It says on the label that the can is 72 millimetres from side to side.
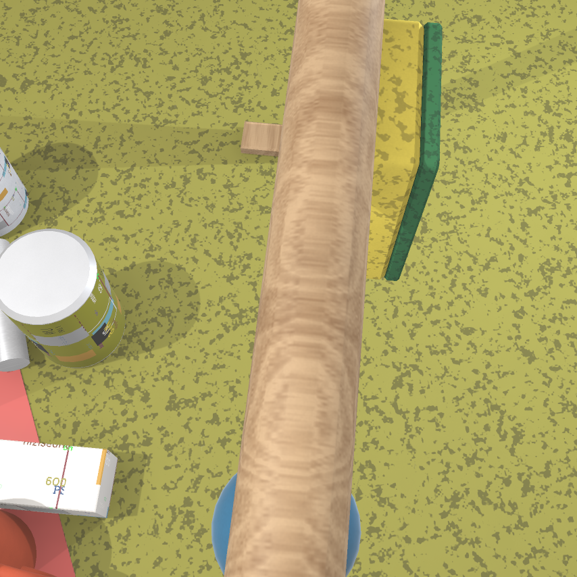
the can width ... 72 millimetres
